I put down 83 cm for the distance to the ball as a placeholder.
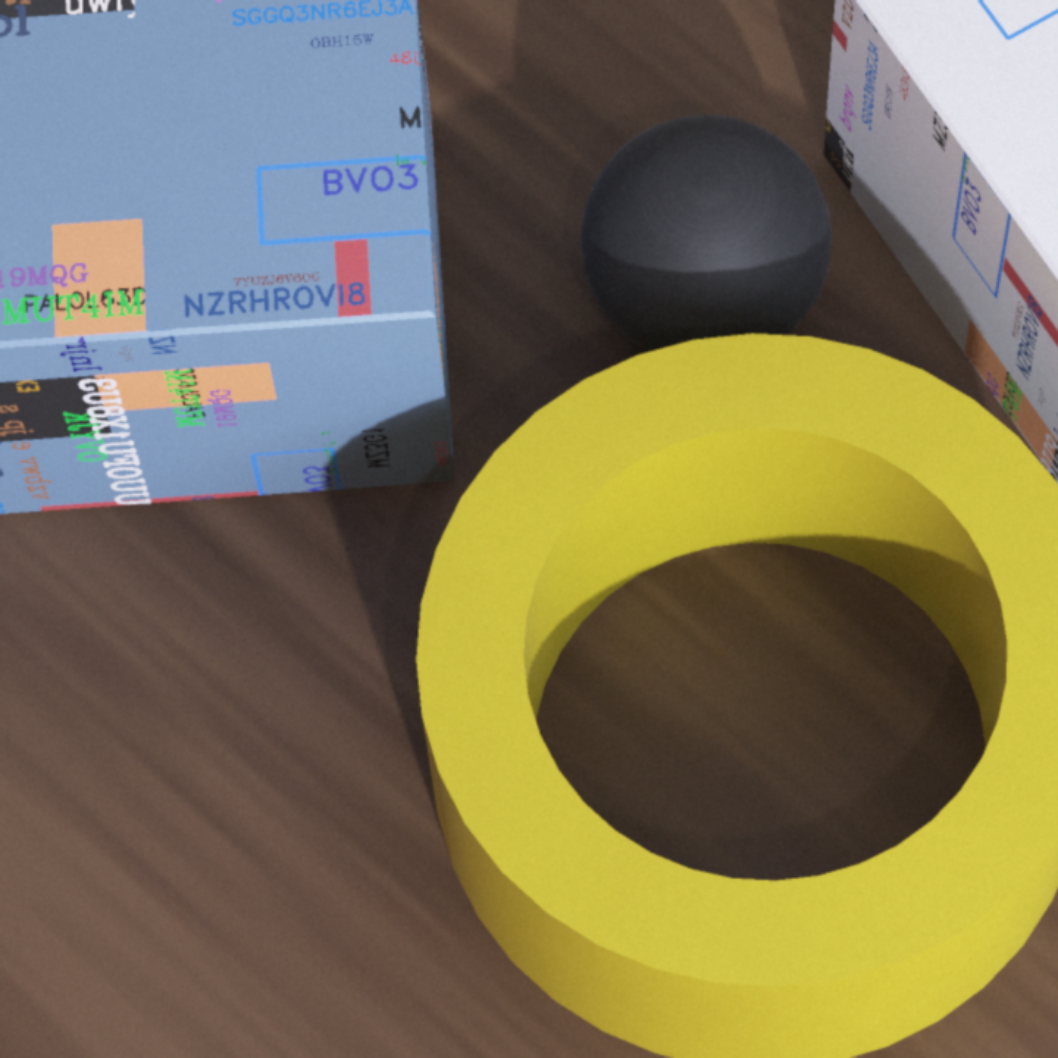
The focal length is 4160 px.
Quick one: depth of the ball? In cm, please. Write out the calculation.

True size ≈ 4.2 cm
Opposite edges: (582, 245), (827, 213)
Size in the image = √((827 - 582)² + (245 - 213)²) = 247 px
Depth = focal length · true size / size in the image = 4160 · 4.2 / 247 = 70.7 cm
